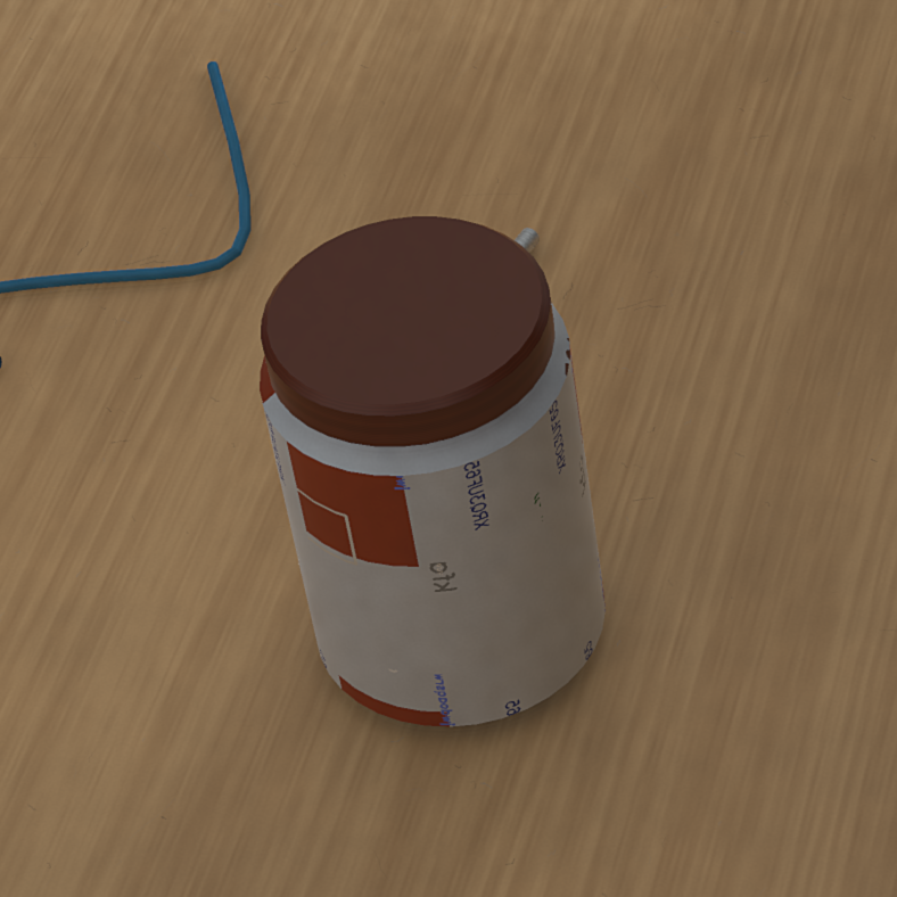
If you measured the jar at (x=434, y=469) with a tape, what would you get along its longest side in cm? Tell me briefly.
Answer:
The true length of the jar at (x=434, y=469), not its pixel size, is 13.9 cm.
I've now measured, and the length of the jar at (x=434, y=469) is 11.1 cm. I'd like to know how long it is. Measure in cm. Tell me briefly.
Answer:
The overall length of the jar at (x=434, y=469) works out to 11.1 cm.
